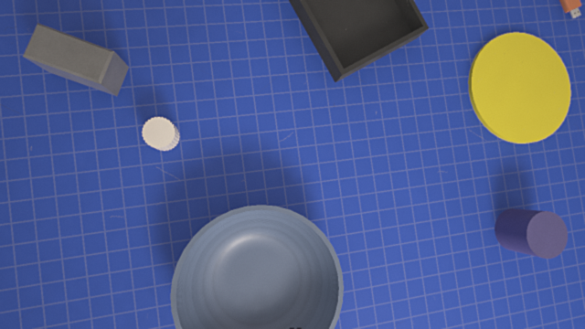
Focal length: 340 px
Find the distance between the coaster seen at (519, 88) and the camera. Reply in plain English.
11 in from the camera.
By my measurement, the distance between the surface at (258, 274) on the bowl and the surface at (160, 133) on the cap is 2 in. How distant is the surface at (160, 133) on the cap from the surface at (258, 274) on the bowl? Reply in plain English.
The stated value is 2 in.
